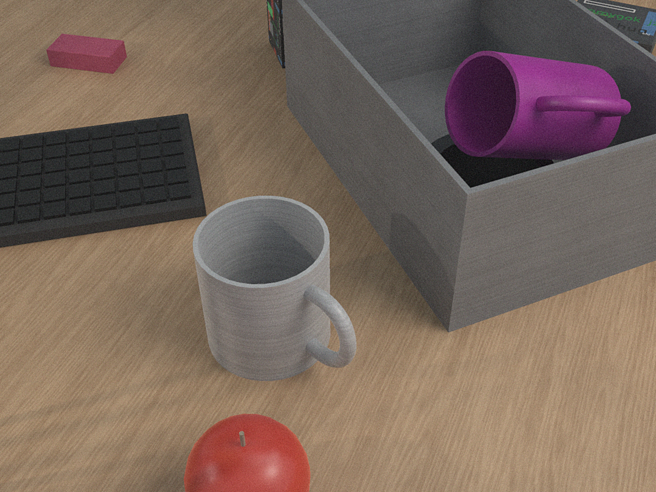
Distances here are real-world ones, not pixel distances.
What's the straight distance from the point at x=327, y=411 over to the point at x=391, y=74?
38.1 centimeters
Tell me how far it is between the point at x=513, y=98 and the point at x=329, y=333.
22.4 centimeters
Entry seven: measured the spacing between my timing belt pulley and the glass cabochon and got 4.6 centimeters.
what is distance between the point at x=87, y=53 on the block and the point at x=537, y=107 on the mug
46.1 centimeters
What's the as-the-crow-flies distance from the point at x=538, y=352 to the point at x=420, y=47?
34.7 centimeters
